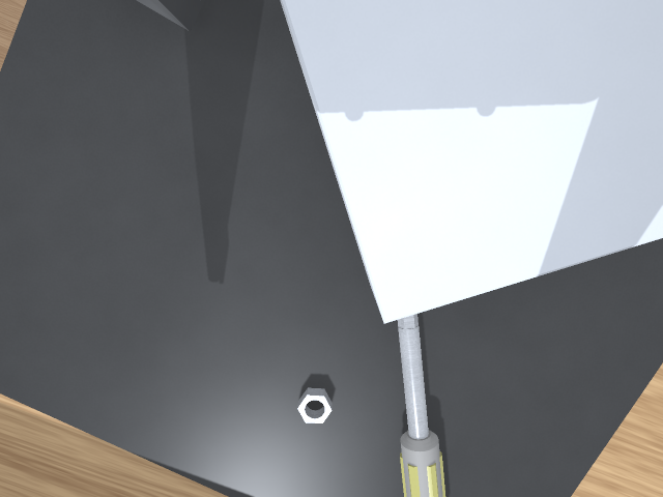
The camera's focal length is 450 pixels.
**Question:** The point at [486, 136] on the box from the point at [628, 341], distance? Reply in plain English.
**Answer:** Approximately 12.7 cm.

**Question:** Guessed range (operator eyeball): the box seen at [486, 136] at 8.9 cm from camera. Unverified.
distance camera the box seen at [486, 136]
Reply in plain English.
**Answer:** It's about 13.1 cm away.

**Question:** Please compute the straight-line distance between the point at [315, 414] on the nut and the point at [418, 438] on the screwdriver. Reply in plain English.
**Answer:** I get 4.5 cm.

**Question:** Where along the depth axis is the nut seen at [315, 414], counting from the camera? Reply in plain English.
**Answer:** I'd estimate 19.5 cm.

